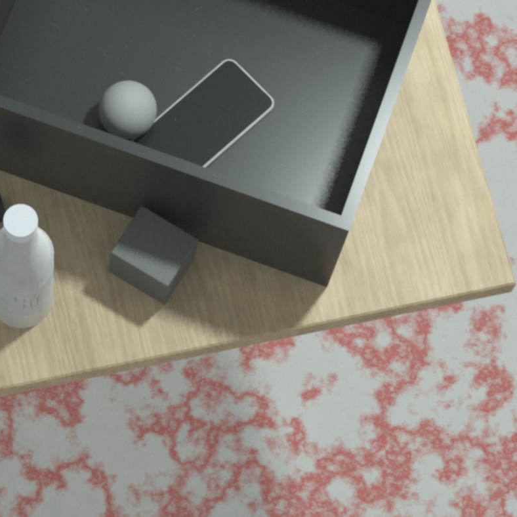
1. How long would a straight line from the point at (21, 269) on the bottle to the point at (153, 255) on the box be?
0.17 m.
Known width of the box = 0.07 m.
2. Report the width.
0.07 m.
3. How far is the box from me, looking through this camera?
2.31 m.
